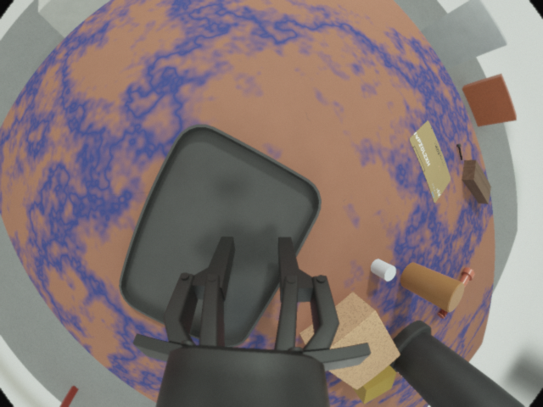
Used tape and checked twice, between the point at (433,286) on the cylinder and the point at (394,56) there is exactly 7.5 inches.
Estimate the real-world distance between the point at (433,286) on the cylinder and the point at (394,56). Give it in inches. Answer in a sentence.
I'll go with the given 7.5 inches.
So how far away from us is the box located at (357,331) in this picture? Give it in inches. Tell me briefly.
Depth: 4 inches.
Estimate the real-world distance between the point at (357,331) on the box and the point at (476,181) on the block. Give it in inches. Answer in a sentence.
I get 7.7 inches.
